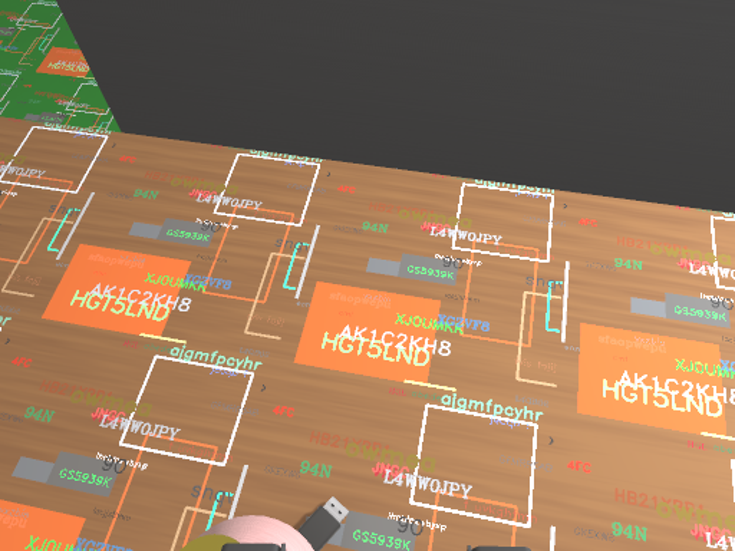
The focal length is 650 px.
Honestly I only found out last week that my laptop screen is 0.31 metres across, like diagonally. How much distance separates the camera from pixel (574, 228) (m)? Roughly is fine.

About 0.52 metres

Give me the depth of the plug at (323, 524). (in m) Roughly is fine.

About 0.4 metres

